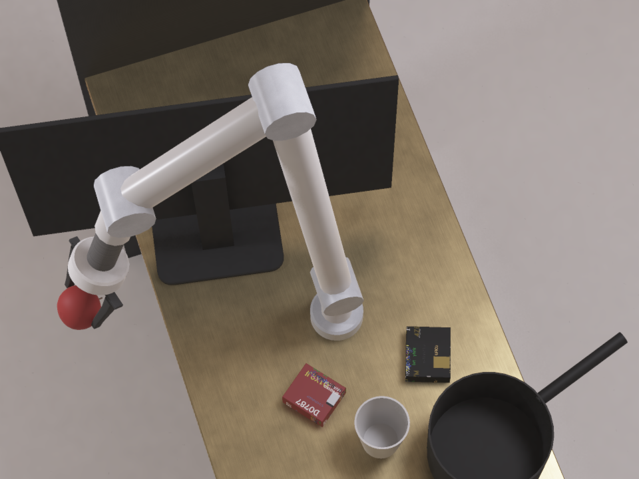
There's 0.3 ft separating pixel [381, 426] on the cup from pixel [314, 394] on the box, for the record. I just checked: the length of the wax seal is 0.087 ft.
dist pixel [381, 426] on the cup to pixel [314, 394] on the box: 0.3 ft
